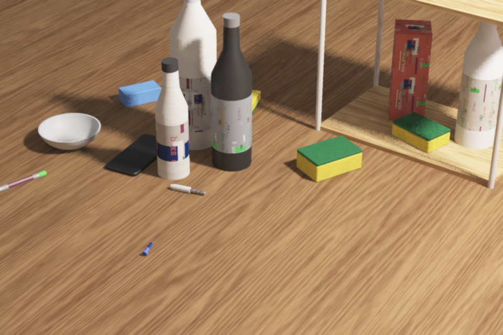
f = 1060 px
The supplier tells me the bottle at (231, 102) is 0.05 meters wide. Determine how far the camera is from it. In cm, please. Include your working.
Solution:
True size = 5.0 cm, as given
Edge pixels: (211, 92), (251, 92)
Size in the image = 251 - 211 = 40 px
Depth = focal length * true size / size in the image = 1060 * 5.0 / 40 = 132.5 cm
